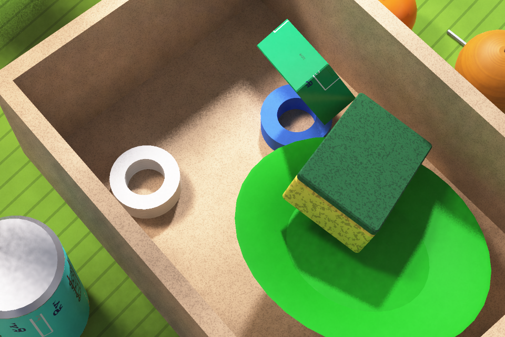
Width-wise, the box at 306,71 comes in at 31 millimetres.
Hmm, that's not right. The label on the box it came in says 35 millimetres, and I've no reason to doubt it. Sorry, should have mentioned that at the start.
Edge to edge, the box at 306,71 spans 35 millimetres.
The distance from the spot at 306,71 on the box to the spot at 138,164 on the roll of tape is 195 millimetres.
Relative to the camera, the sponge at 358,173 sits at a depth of 804 millimetres.
